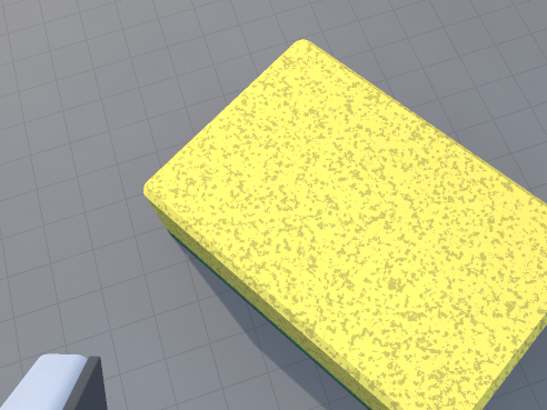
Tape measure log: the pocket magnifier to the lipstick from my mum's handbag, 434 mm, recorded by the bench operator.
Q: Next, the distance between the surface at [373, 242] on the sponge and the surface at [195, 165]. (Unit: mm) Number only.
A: 57
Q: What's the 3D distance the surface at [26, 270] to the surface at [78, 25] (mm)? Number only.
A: 103
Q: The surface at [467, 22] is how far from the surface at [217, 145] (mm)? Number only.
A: 117
